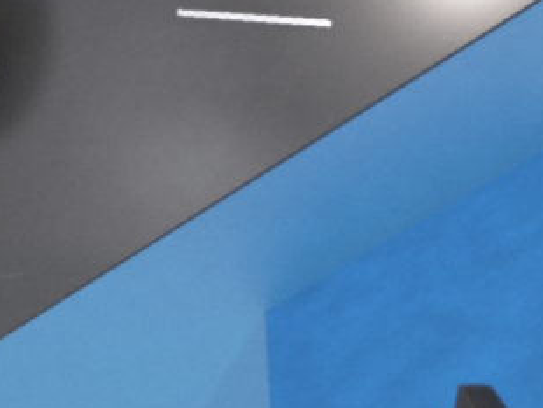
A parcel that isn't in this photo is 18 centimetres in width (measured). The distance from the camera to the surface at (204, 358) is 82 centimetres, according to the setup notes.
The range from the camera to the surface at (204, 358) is 82 centimetres.
